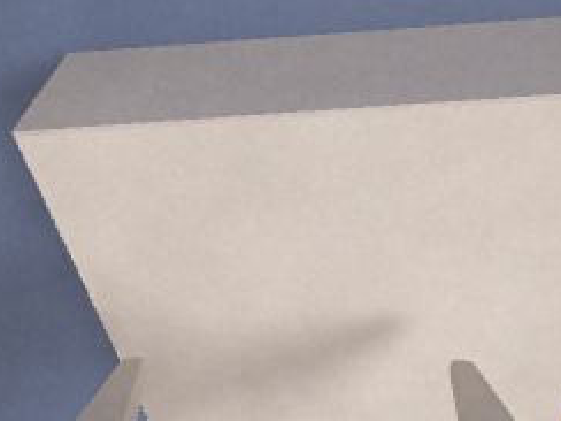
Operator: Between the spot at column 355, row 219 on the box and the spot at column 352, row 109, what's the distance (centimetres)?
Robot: 2.9 centimetres
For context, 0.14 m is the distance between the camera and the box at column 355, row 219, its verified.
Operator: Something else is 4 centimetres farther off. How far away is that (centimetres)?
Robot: 18 centimetres
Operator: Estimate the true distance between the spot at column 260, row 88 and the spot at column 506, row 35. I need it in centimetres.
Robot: 6.3 centimetres
